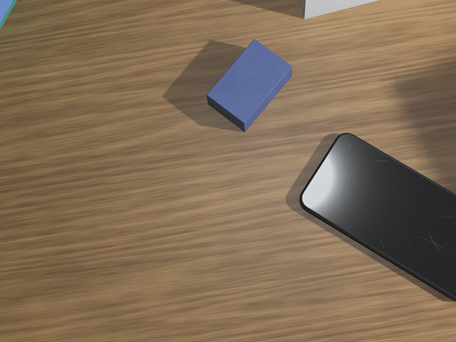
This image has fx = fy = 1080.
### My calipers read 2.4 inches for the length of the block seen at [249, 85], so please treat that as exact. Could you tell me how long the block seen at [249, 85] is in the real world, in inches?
2.4

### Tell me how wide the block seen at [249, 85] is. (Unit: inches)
1.6

